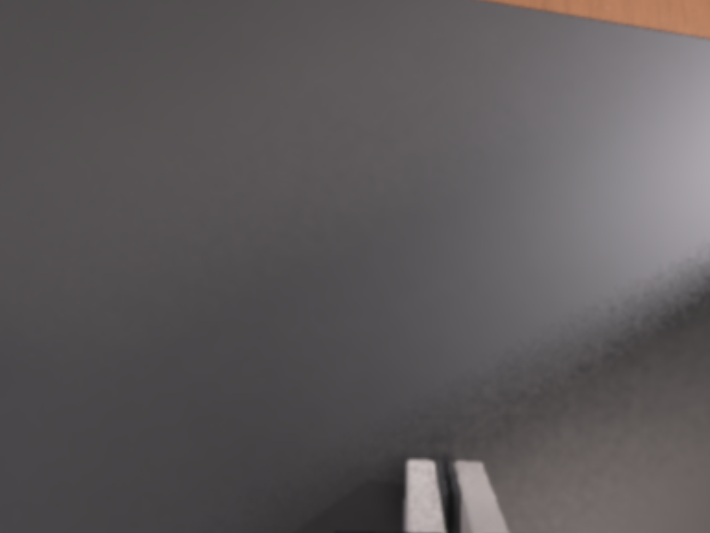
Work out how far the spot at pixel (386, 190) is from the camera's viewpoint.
about 6.7 inches

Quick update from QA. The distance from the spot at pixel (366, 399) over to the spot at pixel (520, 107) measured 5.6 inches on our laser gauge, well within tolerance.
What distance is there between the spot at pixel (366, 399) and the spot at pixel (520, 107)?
5.6 inches

